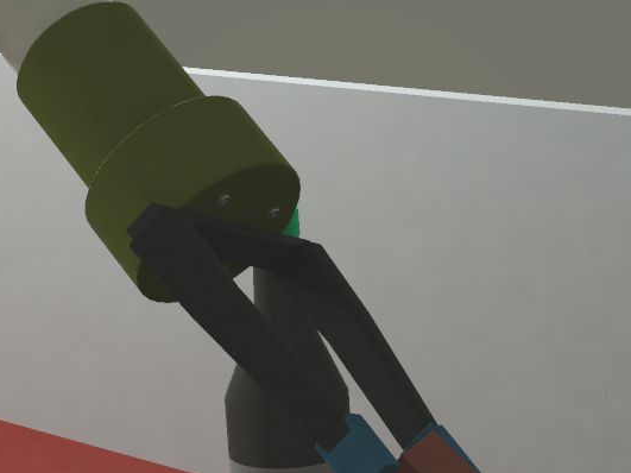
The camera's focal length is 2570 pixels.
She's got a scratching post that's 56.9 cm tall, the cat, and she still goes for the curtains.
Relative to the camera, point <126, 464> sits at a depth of 210.2 cm.
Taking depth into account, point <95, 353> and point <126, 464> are 9.9 cm apart.
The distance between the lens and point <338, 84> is 185.8 cm.
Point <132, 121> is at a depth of 92.4 cm.
